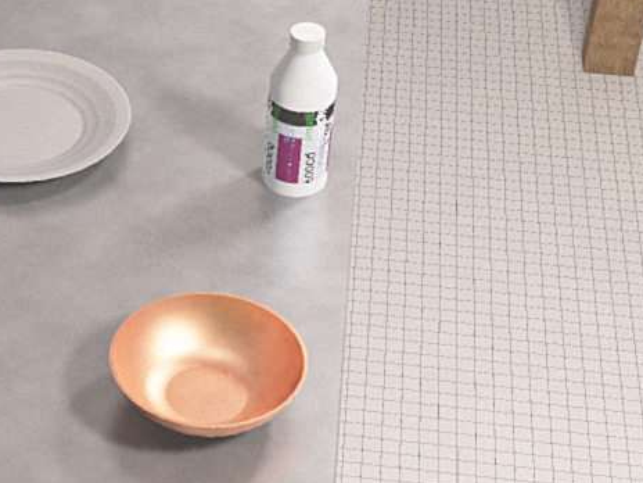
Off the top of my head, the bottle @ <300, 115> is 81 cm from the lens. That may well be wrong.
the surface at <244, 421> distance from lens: 145 cm
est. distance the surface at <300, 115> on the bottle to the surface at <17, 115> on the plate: 30 cm
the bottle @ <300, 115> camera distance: 163 cm
